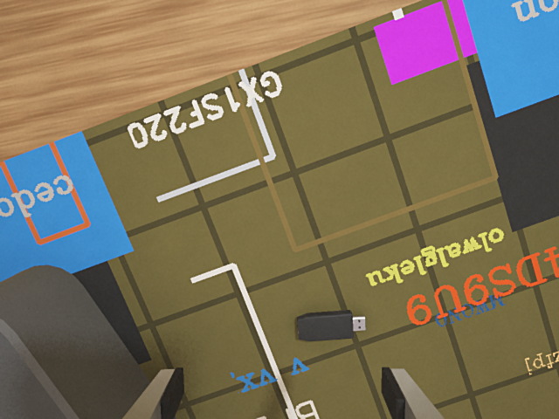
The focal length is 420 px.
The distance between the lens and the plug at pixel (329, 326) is 8.9 inches.
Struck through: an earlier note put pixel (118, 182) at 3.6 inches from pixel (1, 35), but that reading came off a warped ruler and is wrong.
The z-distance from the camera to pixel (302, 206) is 8.8 inches.
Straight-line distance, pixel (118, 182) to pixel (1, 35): 3.5 inches.
